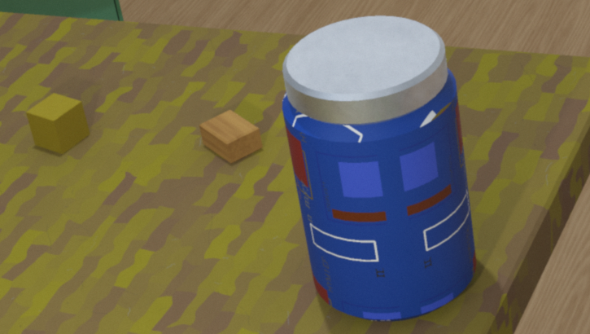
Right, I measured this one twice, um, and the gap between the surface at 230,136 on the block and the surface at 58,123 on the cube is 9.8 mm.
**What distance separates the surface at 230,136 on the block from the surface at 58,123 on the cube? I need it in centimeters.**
9.8 mm can't be right. It looks like about 9.8 cm.

